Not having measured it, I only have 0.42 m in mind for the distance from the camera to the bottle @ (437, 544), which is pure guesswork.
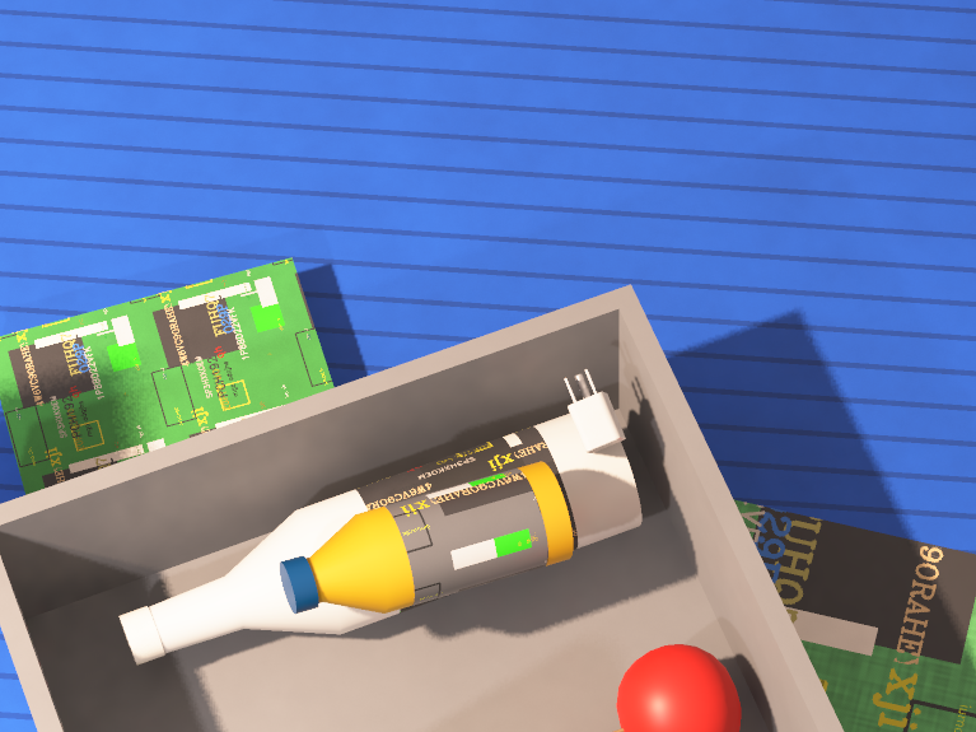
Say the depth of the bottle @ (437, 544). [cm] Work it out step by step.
Actual span ~ 5.5 cm
Endpoints: (411, 499), (439, 596)
Apparent span = sqrt((439 - 411)**2 + (596 - 499)**2) = 101 px
Focal length ~ 3270 px
Distance from the camera = focal length * actual span / apparent span = 3270 * 5.5 / 101 = 178.1 cm
